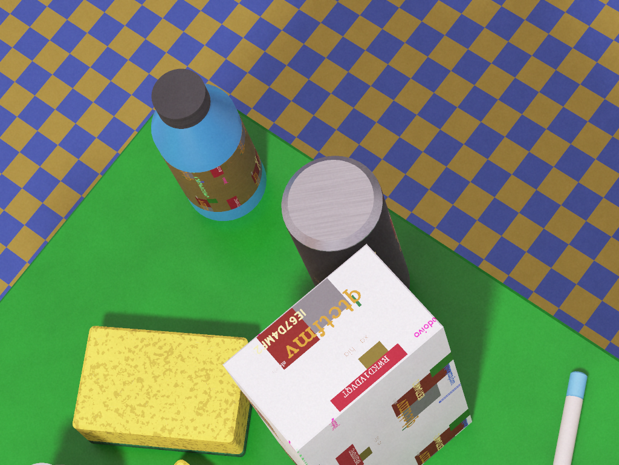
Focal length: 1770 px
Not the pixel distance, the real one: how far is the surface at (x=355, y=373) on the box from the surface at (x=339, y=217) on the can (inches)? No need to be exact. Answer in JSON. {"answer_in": 4}
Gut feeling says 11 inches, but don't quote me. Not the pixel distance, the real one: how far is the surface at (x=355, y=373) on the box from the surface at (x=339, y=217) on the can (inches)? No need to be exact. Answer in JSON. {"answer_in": 4}
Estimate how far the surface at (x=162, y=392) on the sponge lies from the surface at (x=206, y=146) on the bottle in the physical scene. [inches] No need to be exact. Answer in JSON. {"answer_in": 6}
